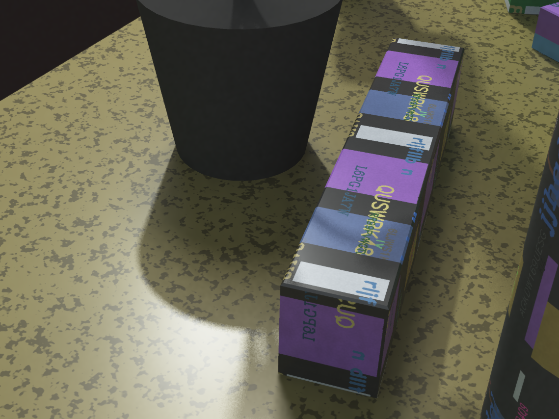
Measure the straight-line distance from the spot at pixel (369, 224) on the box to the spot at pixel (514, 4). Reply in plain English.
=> Roughly 304 millimetres.
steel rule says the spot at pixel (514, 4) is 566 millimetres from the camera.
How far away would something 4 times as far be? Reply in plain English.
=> It works out to 2264 millimetres.
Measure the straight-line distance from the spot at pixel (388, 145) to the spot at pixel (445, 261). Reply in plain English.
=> Straight line: 58 millimetres.
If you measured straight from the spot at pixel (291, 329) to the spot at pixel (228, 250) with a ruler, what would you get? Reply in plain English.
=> 81 millimetres
